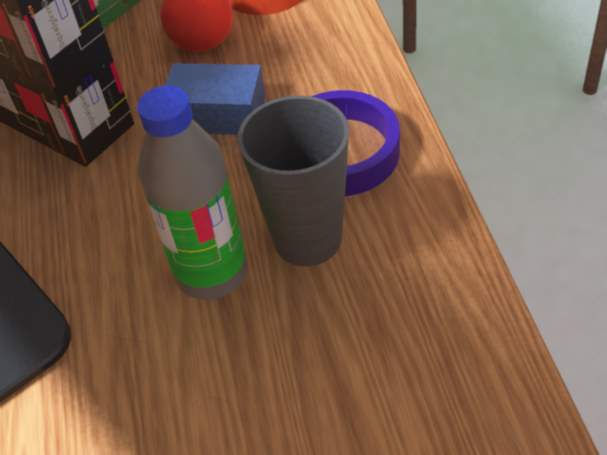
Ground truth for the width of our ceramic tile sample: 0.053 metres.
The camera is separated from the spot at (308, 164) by 0.61 metres.
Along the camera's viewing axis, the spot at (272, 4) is 0.8 metres out.
